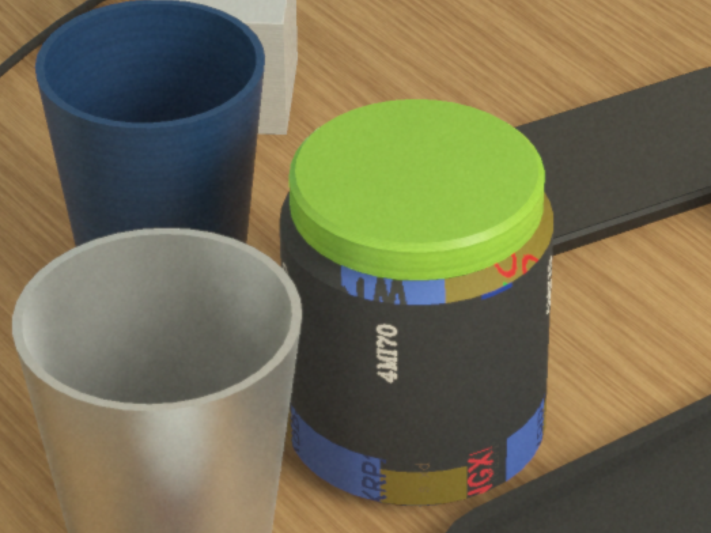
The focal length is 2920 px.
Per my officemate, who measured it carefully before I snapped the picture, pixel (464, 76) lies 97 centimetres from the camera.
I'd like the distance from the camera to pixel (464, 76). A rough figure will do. 97 centimetres
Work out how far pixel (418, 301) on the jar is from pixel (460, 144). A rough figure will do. Roughly 5 centimetres
